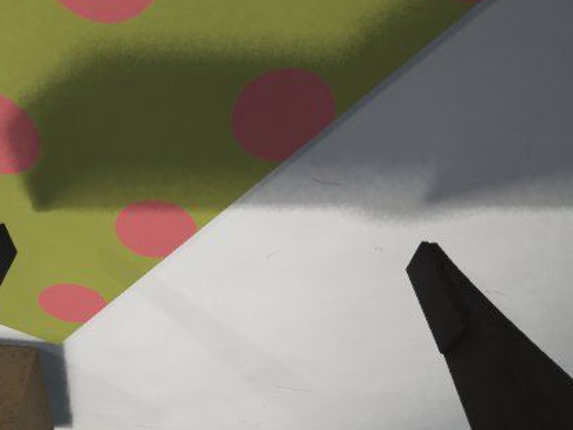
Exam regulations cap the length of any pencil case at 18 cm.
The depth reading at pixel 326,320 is 17.2 cm.
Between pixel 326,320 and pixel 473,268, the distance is 5.8 cm.
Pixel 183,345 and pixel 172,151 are 10.4 cm apart.
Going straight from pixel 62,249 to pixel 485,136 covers 12.9 cm.
